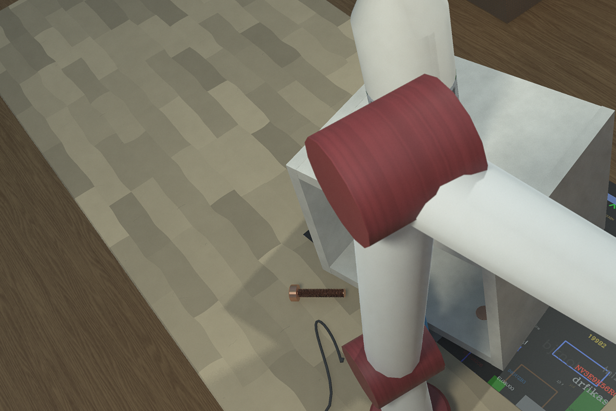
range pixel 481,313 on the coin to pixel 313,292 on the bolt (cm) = 22.1
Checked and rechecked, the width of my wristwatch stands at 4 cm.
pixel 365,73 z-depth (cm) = 77.3
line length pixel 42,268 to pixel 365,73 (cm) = 156
